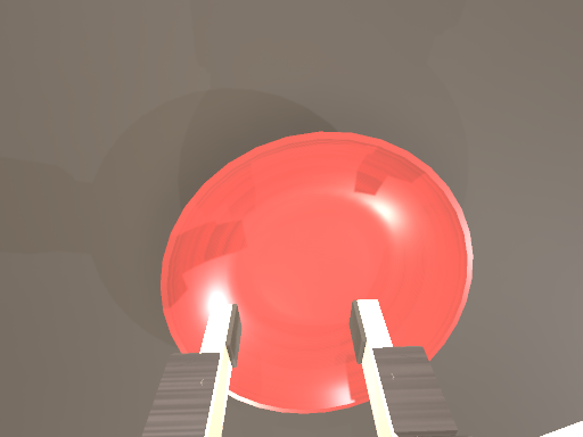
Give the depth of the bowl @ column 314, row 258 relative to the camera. ~17 centimetres
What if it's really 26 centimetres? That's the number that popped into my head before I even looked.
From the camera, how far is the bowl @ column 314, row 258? ~17 centimetres
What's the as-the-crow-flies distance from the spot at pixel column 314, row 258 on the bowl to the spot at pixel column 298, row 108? ~9 centimetres
